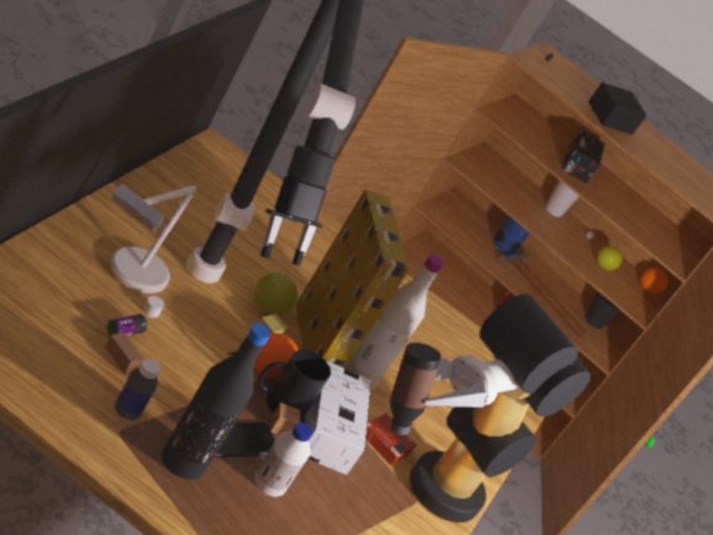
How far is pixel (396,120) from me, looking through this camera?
3.32 m from the camera.

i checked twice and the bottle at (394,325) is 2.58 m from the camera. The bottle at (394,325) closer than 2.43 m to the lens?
No

